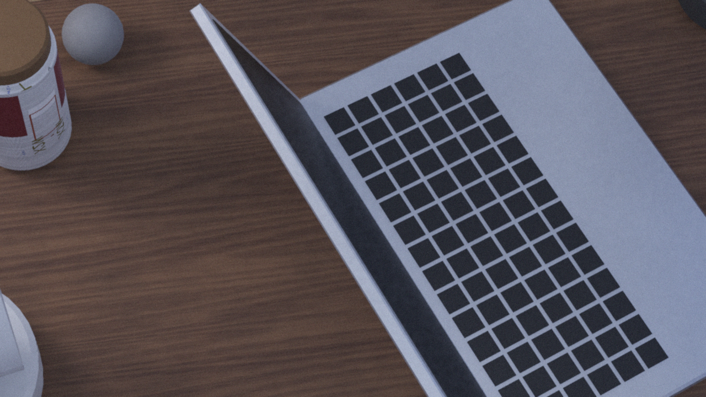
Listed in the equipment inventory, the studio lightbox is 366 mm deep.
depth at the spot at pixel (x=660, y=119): 1149 mm.
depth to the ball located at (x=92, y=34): 1104 mm.
